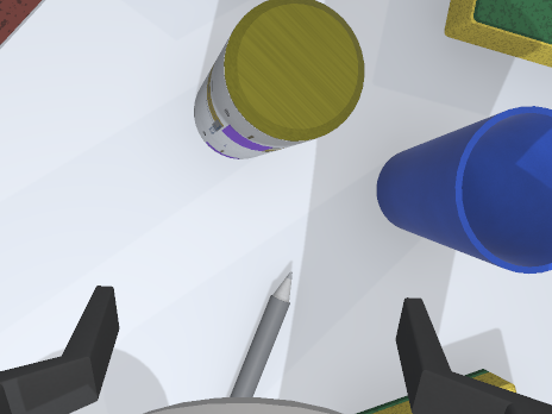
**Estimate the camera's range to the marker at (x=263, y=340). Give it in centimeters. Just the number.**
33.8

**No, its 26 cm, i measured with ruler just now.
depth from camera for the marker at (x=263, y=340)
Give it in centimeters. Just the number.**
26

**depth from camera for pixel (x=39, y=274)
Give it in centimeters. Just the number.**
24.8

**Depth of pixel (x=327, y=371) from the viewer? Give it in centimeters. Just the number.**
27.7

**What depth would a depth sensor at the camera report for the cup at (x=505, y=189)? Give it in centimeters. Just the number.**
24.9

